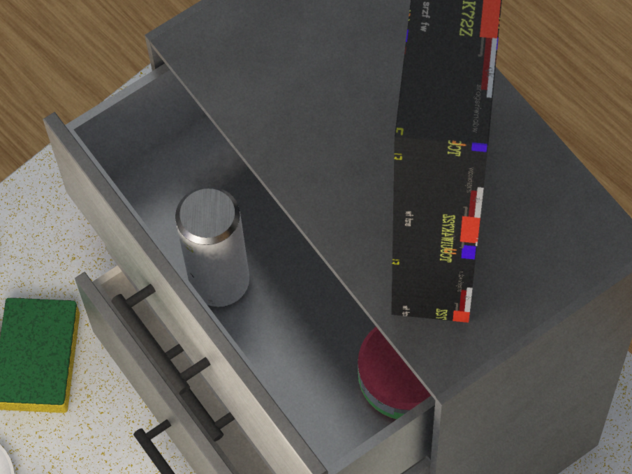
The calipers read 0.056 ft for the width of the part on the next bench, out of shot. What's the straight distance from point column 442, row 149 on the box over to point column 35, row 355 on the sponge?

It comes to 2.7 ft.

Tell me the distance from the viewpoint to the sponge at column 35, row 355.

6.3 ft, roughly.

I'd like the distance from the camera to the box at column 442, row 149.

Around 4 ft.

